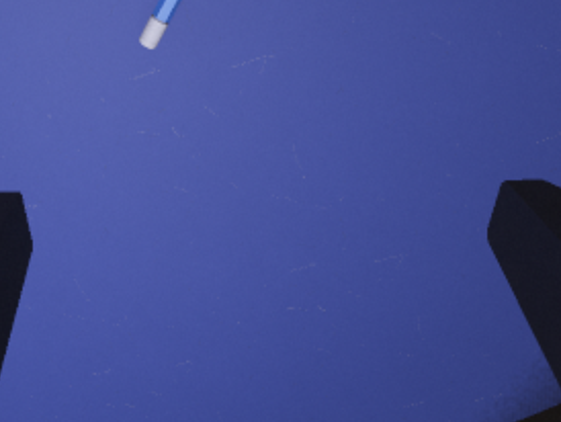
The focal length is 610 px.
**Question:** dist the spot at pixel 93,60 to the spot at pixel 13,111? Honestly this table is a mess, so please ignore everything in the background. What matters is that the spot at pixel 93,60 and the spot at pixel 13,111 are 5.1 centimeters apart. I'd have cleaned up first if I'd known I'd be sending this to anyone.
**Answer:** 5.1 centimeters

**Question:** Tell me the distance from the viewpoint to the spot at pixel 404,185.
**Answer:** 35.1 centimeters

